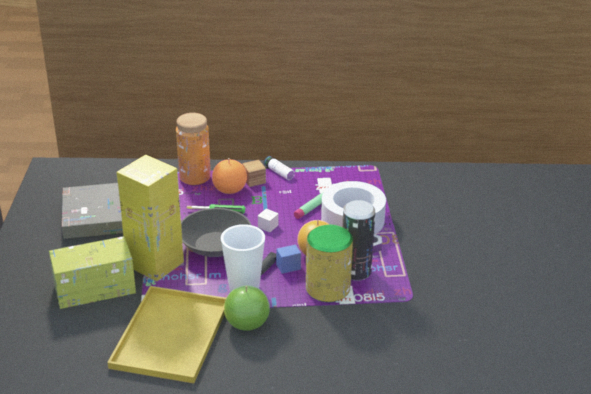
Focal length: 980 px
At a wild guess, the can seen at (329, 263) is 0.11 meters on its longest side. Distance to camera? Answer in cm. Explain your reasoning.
Actual size: about 12.6 cm
Edges: (328, 302), (330, 225)
Apparent size = sqrt((330 - 328)^2 + (302 - 225)^2) = 77 px
Distance from the camera = focal length * actual size / apparent size = 980 * 12.6 / 77 = 160.4 cm
